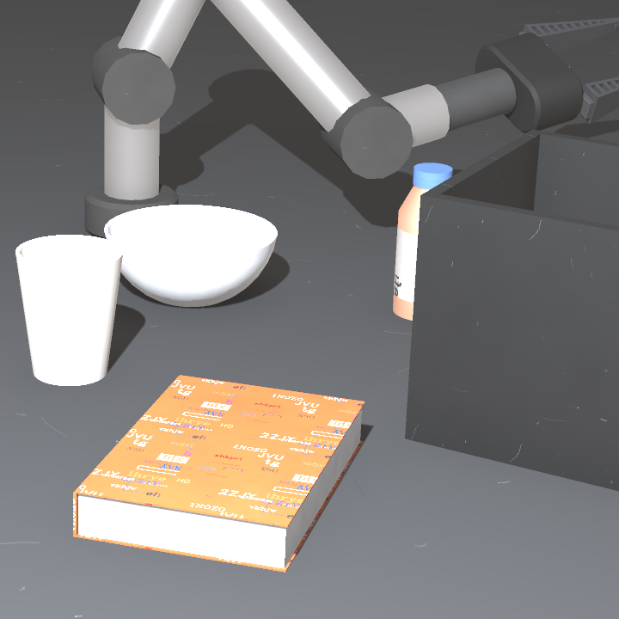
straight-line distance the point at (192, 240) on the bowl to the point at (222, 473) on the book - 452 millimeters
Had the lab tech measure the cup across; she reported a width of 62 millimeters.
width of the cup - 62 millimeters
